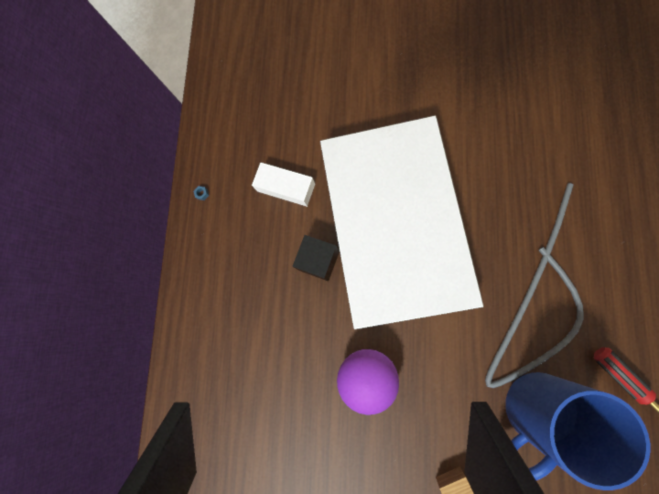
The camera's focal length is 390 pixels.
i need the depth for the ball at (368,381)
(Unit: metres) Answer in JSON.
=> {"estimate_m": 0.385}
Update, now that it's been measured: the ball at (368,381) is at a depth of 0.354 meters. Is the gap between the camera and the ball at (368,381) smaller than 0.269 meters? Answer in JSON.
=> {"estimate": false}
